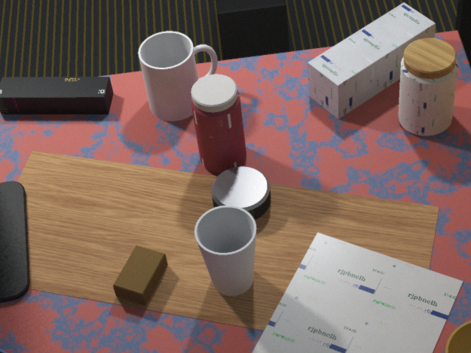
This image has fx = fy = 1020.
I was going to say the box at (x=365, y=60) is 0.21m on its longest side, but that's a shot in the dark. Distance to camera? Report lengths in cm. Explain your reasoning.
Actual size ≈ 22.0 cm
Edge pixels: (312, 97), (431, 20)
Apparent size = √((431 − 312)² + (97 − 20)²) = 142 px
Distance from the camera = focal length × actual size / apparent size = 1020 × 22.0 / 142 = 158.0 cm
